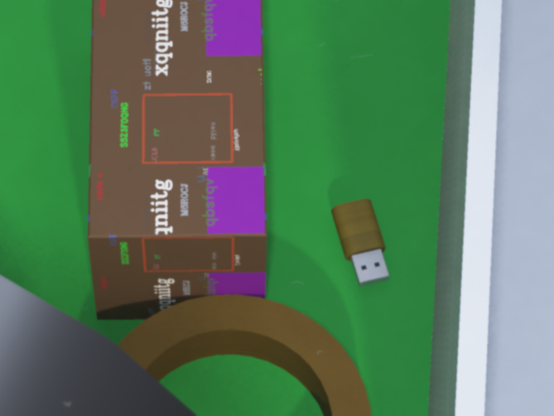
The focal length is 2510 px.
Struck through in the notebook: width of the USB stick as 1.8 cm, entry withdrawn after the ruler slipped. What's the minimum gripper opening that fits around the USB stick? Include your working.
Depth ≈ 97.1 cm
Edge pixels: (342, 248), (381, 236)
Apparent size = sqrt((381 - 342)^2 + (248 - 236)^2) = 41 px
Actual size = depth * apparent size / focal length = 97.1 * 41 / 2510 = 1.6 cm
